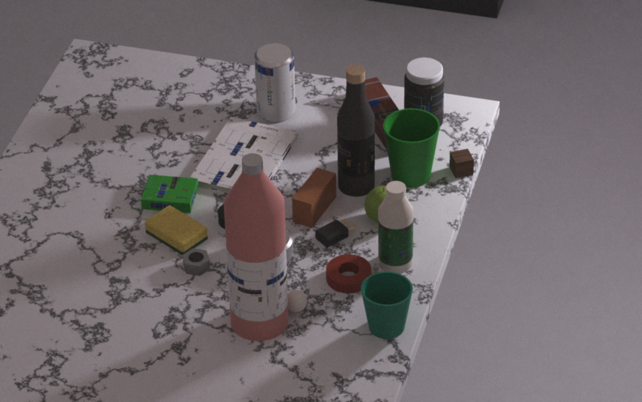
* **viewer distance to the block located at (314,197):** 3.44 meters.
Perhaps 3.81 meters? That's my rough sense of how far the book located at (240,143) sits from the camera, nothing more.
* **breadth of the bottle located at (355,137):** 0.06 meters.
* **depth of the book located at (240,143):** 3.62 meters.
